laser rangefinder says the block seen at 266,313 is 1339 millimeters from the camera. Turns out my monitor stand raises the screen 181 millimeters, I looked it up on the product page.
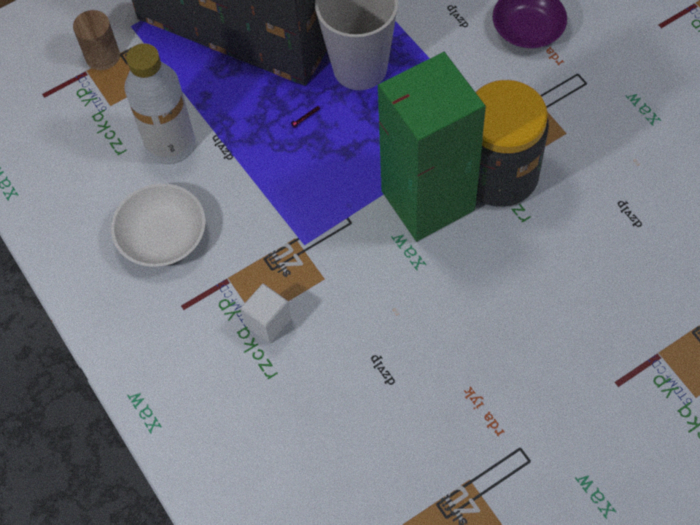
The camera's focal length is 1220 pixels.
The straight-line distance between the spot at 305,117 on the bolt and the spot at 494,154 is 274 millimeters.
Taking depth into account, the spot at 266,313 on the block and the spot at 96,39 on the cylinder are 423 millimeters apart.
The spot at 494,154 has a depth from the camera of 1341 millimeters.
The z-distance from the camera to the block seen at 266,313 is 1339 millimeters.
